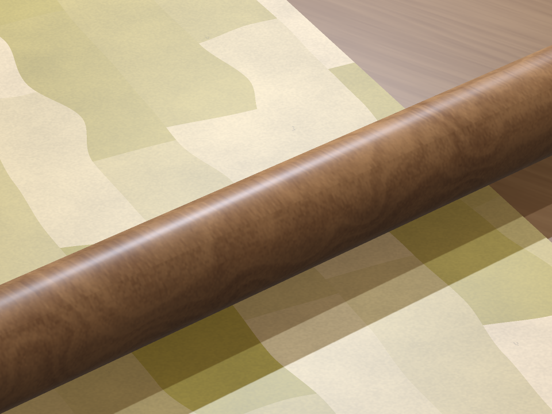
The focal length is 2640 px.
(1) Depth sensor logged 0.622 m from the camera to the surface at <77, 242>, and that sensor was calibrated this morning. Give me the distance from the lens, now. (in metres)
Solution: Depth: 0.622 m.
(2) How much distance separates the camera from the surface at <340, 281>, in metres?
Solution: The depth is 0.607 m.
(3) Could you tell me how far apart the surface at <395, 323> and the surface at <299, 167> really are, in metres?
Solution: 0.042 m
